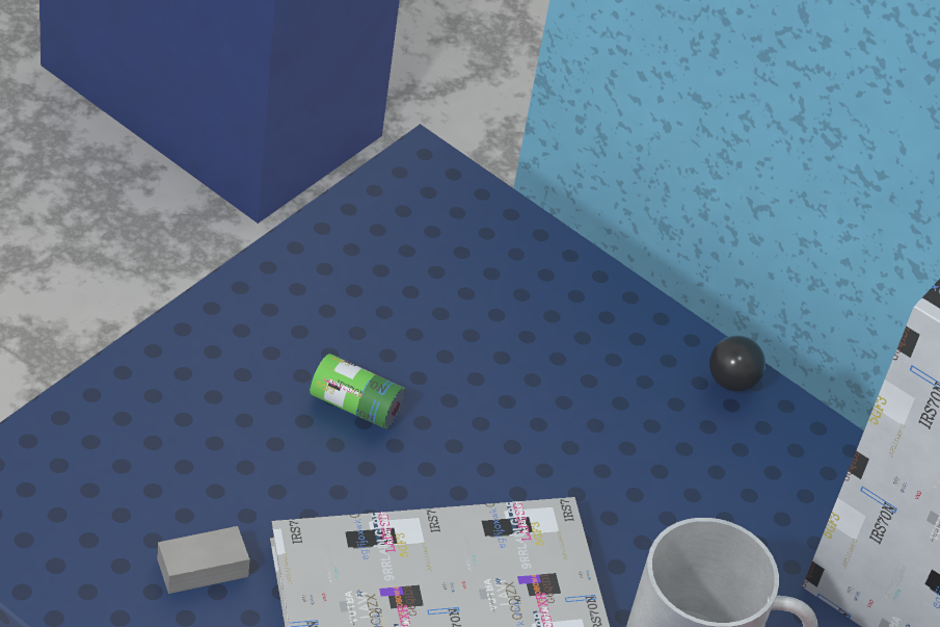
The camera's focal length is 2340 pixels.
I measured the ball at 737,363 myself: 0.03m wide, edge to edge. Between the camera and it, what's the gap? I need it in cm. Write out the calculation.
True size = 3.0 cm (given)
Opposite edges: (709, 363), (764, 363)
Size in pixels = 764 - 709 = 55 px
Distance = focal length × true size / size in pixels = 2340 × 3.0 / 55 = 127.6 cm
